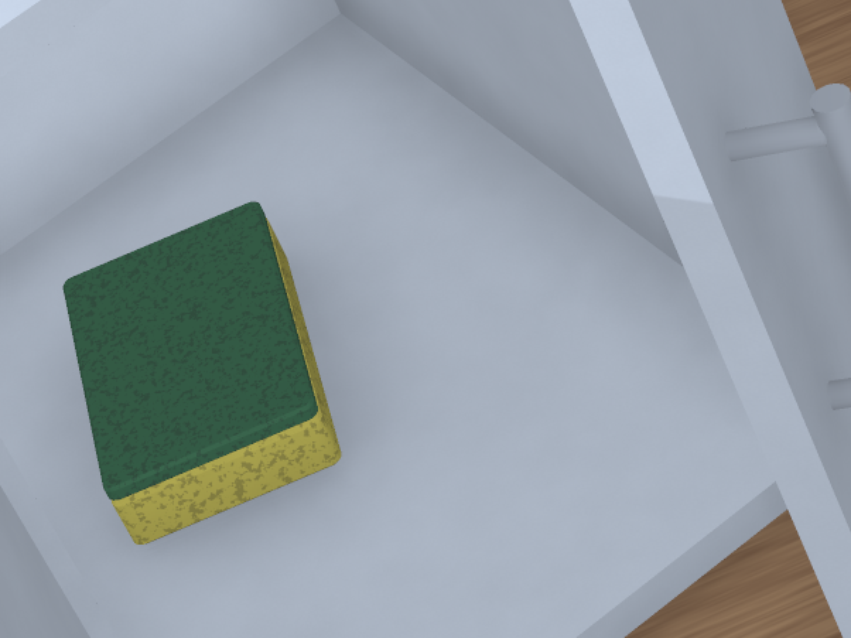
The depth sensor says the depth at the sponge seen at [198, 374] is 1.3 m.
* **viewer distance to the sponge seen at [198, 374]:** 1.3 m
